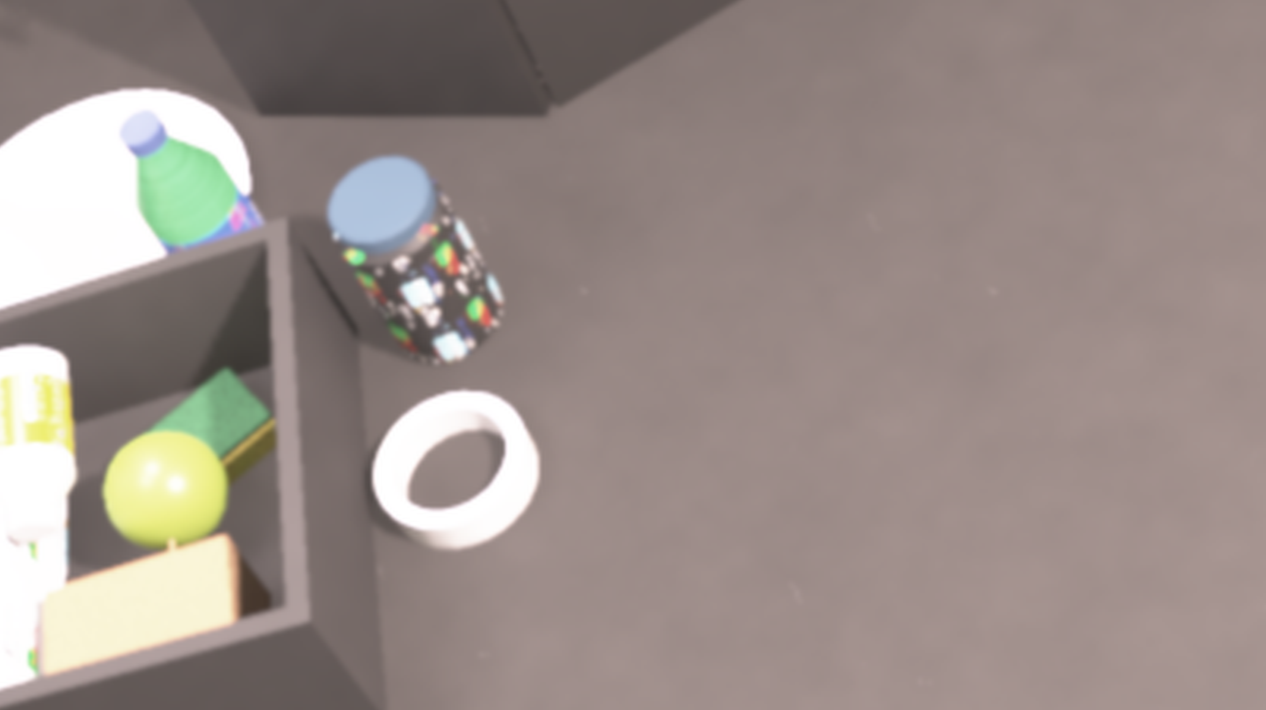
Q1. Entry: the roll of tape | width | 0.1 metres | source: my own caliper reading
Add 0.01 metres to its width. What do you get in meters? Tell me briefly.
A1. That would be 0.11 metres.

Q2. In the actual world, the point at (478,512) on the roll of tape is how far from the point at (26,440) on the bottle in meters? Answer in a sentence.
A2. Taking depth into account, the point at (478,512) on the roll of tape and the point at (26,440) on the bottle are 0.29 metres apart.

